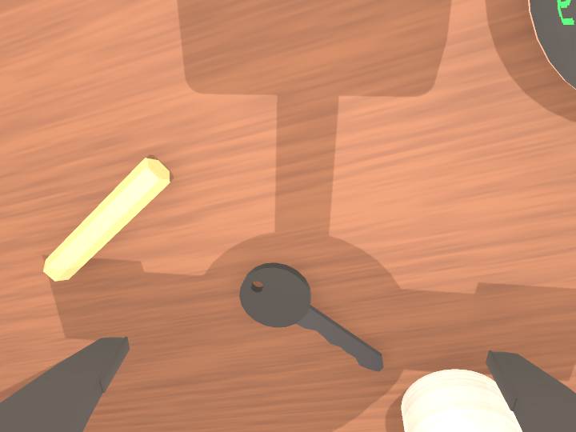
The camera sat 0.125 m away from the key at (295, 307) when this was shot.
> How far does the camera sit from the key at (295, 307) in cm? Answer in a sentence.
The answer is 12.5 cm.
